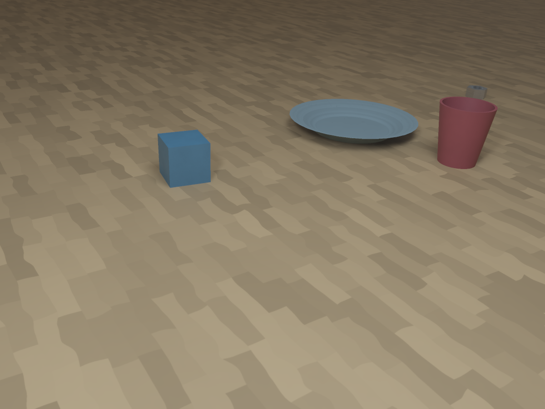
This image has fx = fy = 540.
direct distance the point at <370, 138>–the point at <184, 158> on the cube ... 25.2 centimetres.
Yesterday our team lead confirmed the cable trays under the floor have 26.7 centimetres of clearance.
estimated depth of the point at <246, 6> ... 198.1 centimetres.
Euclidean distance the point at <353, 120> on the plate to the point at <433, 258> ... 38 centimetres.
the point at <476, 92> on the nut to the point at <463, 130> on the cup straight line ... 36.5 centimetres.
